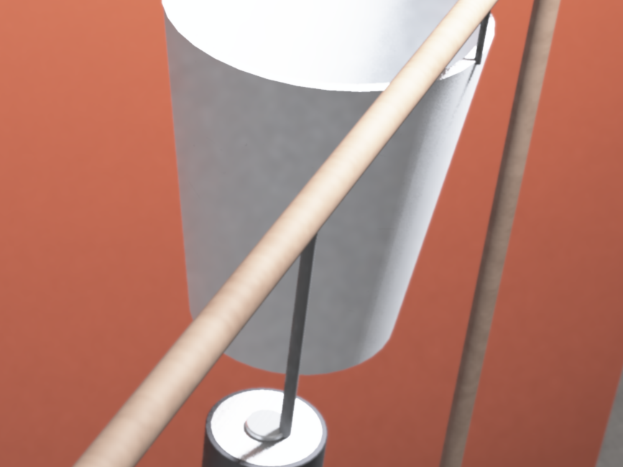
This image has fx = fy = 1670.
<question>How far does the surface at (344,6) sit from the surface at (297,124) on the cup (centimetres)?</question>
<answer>8 centimetres</answer>
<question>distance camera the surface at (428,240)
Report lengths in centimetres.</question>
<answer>81 centimetres</answer>
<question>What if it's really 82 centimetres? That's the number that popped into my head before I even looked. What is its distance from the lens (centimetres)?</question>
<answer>81 centimetres</answer>
